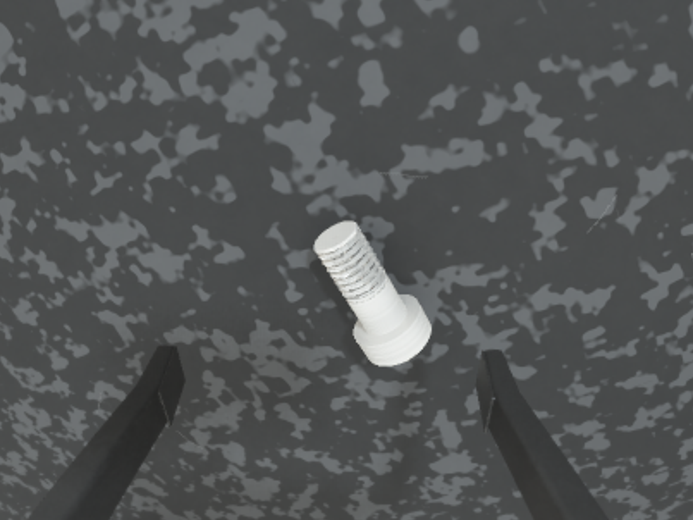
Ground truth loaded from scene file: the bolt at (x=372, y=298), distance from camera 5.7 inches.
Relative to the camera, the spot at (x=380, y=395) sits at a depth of 7.3 inches.
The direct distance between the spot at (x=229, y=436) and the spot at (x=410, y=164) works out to 4.9 inches.
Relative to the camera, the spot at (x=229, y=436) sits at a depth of 8.1 inches.
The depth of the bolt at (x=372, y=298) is 5.7 inches.
